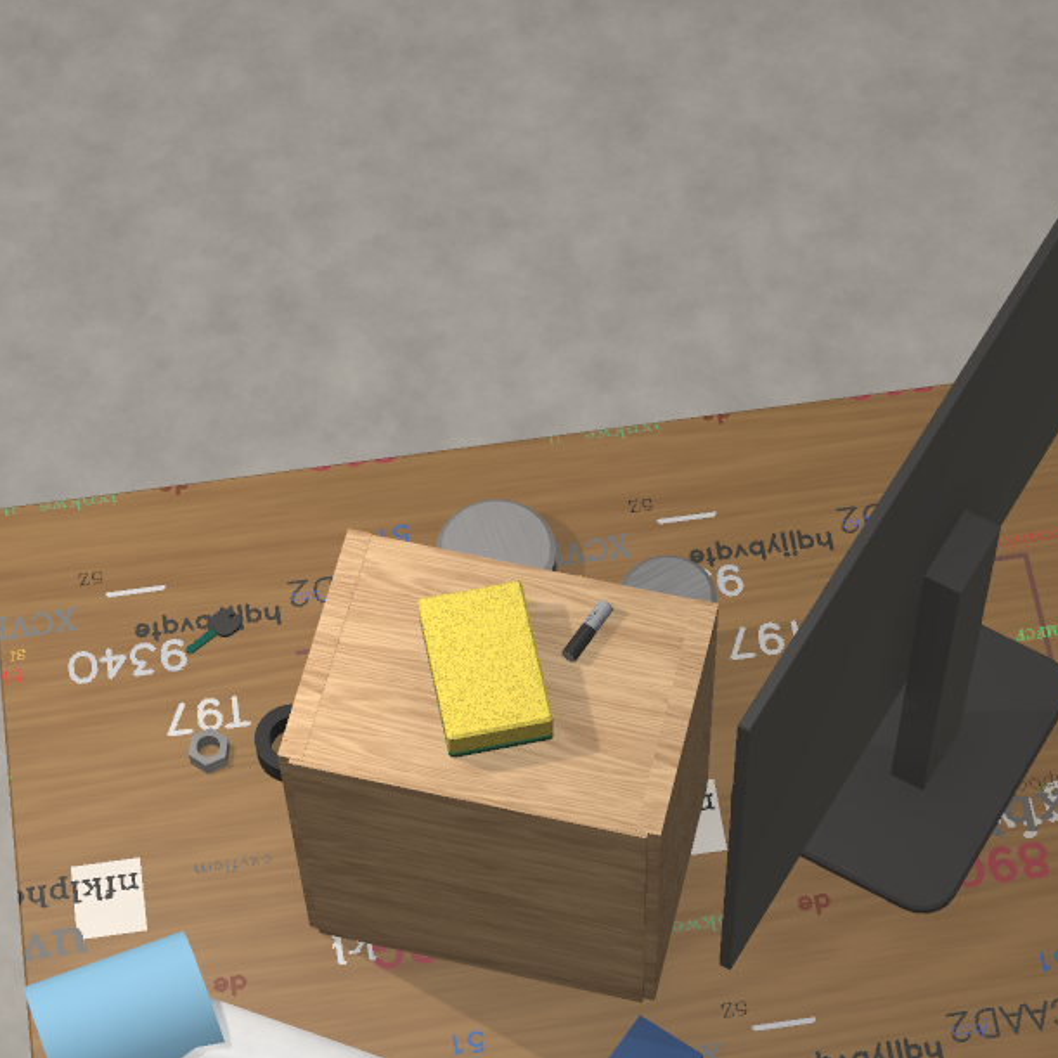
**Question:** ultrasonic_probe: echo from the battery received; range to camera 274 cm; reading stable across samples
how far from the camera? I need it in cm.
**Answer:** 274 cm

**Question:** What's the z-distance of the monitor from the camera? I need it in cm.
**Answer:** 277 cm

